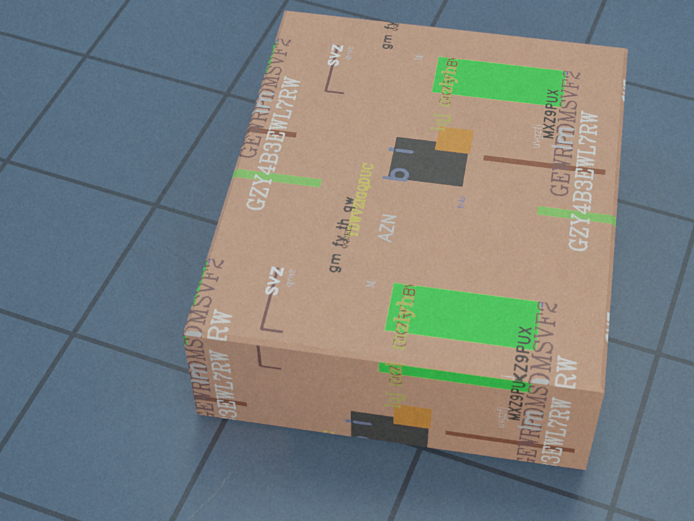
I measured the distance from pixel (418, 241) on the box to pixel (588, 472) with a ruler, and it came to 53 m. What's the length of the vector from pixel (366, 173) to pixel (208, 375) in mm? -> 50 mm
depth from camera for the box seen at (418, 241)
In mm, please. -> 249 mm
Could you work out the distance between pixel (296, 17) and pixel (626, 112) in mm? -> 79 mm
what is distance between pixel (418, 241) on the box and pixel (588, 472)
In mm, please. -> It looks closer to 53 mm, so I'd double-check that 53 m.
